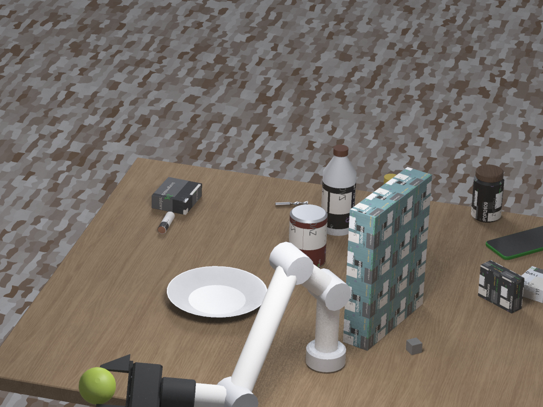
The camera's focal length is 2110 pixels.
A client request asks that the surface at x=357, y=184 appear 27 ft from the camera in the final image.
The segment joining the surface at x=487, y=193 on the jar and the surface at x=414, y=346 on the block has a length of 2 ft.
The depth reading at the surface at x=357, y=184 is 21 ft.
